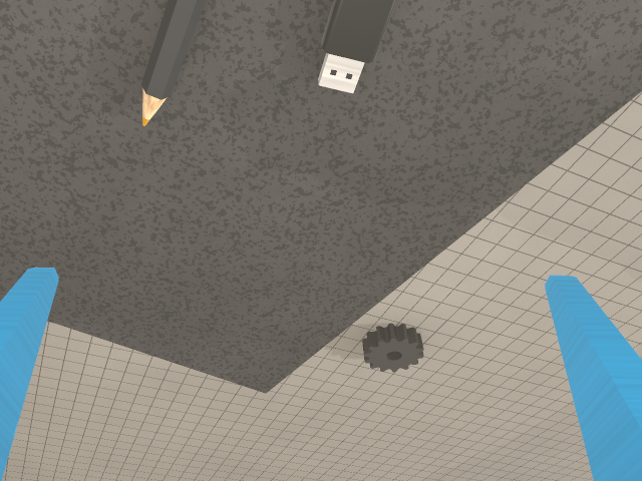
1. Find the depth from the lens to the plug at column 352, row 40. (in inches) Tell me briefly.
About 6.5 in.
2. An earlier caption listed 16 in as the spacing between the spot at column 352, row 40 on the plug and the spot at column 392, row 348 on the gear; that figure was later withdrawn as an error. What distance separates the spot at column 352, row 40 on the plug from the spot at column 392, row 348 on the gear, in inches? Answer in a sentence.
The distance is about 6.5 in.
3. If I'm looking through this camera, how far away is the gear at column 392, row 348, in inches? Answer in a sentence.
That's 11 in.
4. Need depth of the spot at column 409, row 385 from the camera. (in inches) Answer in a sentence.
I'd estimate 12.8 in.
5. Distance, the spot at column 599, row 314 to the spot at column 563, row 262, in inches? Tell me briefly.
Approximately 6 in.
